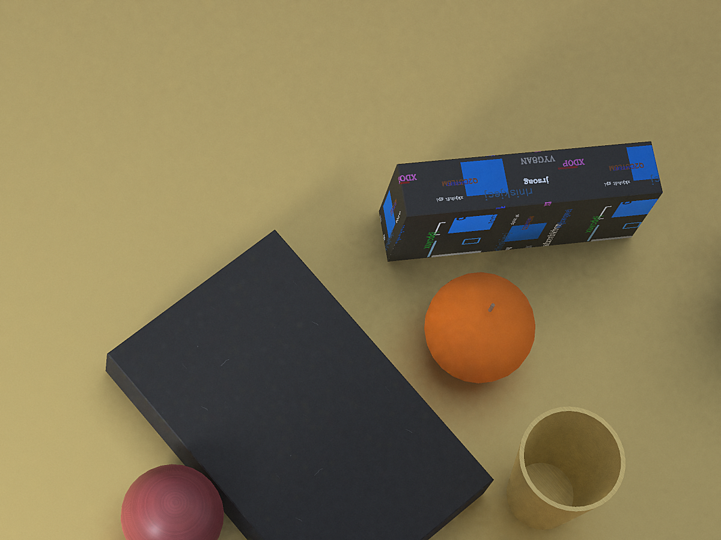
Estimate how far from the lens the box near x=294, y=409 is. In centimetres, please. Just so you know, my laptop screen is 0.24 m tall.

Roughly 137 cm

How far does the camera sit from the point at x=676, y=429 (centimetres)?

Roughly 144 cm

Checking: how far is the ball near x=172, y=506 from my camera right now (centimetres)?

Roughly 130 cm

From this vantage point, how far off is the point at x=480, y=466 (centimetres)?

Roughly 137 cm

